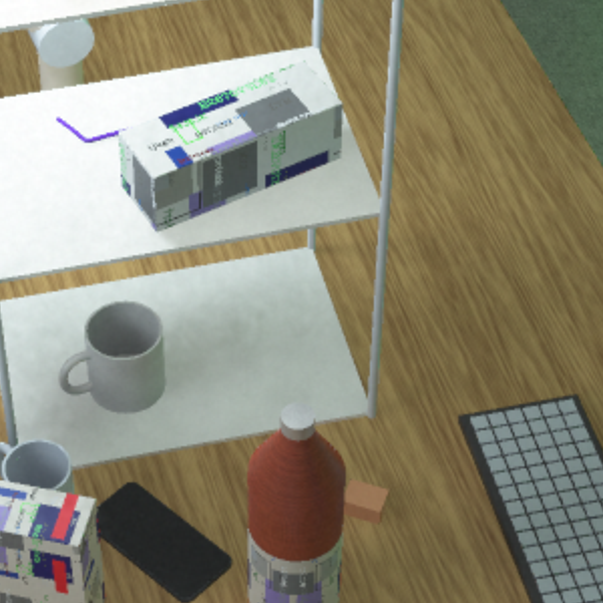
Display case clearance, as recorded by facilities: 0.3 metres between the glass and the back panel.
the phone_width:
0.07 metres
